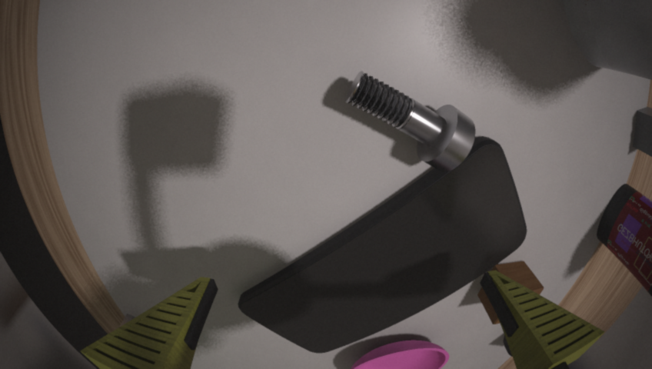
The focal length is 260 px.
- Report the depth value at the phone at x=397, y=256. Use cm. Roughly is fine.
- 11 centimetres from the camera.
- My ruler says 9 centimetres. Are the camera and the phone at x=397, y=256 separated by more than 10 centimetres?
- no
